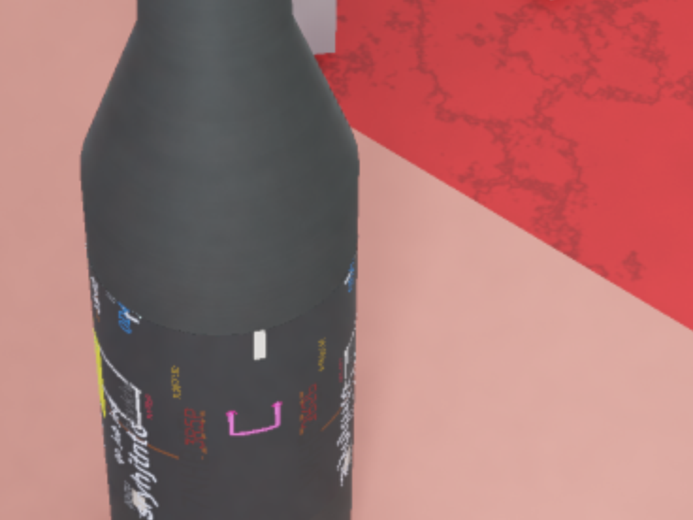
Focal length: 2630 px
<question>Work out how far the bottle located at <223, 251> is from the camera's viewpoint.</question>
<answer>546 mm, roughly.</answer>
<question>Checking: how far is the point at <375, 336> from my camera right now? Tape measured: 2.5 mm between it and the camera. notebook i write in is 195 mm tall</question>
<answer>That 2.5 mm doesn't fit this picture. I'd estimate 716 mm.</answer>
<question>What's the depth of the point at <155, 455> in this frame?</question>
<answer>601 mm or so.</answer>
